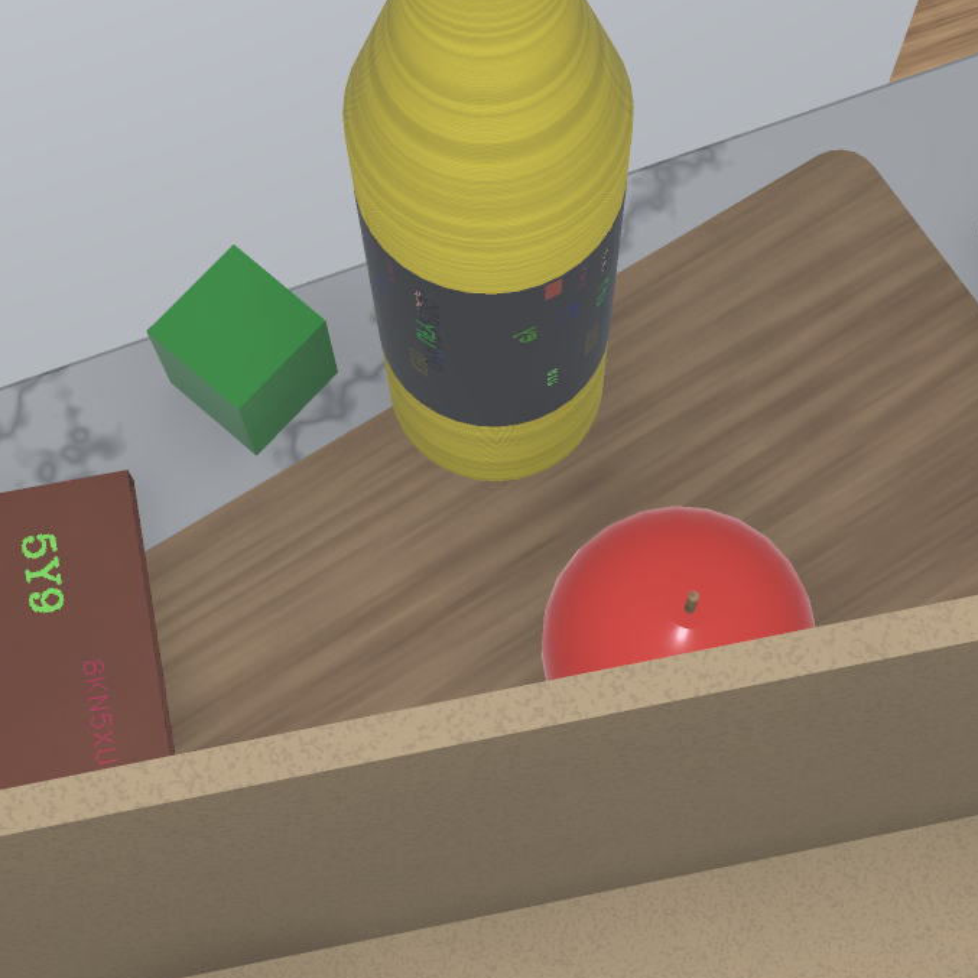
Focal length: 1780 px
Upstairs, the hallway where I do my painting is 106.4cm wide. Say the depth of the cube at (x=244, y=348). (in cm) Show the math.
Physical size ≈ 4.4 cm
Endpoints: (187, 292), (304, 405)
Size in the image = √((304 − 187)² + (405 − 292)²) = 163 px
Distance = focal length × physical size ÷ size in the image = 1780 × 4.4 ÷ 163 = 48.0 cm
